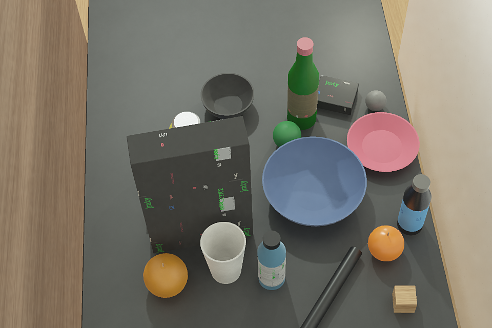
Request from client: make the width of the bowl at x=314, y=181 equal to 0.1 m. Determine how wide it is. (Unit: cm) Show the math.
Depth ≈ 161.1 cm
Endpoints: (262, 177), (366, 185)
Span in the image = √((366 - 262)² + (185 - 177)²) = 104 px
Focal length ≈ 850 px
Actual span = depth · span in the image / focal length = 161.1 · 104 / 850 = 19.7 cm
